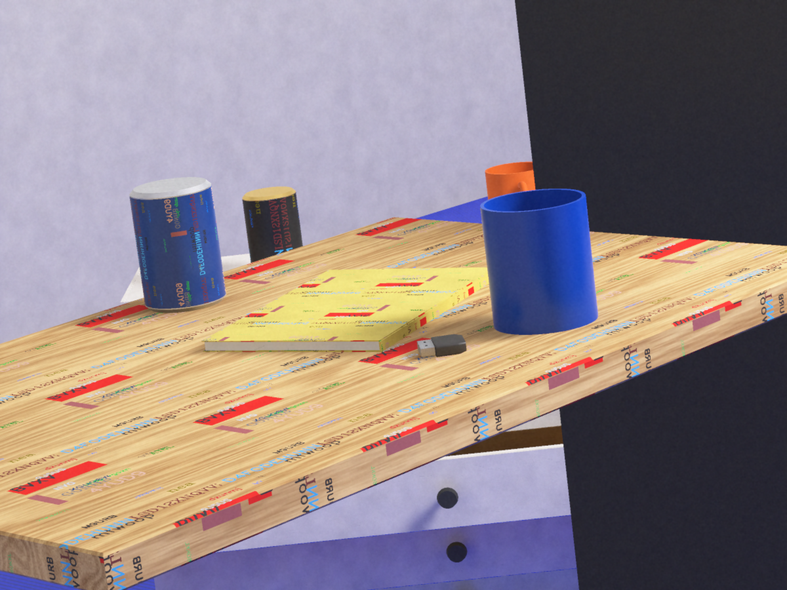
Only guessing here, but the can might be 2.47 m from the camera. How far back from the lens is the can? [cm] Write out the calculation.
Actual span: about 12.0 cm
Opposite edges: (168, 179), (187, 311)
Apparent span = sqrt((187 - 168)^2 + (311 - 179)^2) = 133 px
Focal length: about 2730 px
Depth = focal length * actual span / apparent span = 2730 * 12.0 / 133 = 246.3 cm
